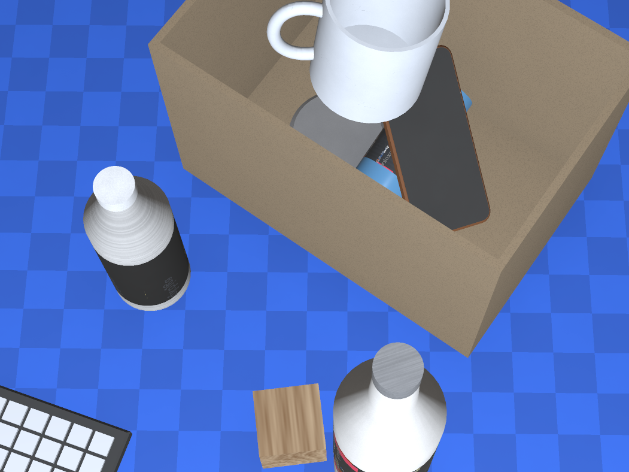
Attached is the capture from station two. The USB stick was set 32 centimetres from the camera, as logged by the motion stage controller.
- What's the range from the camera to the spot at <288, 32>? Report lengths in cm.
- 110.1 cm
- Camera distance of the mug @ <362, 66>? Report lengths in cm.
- 85.6 cm
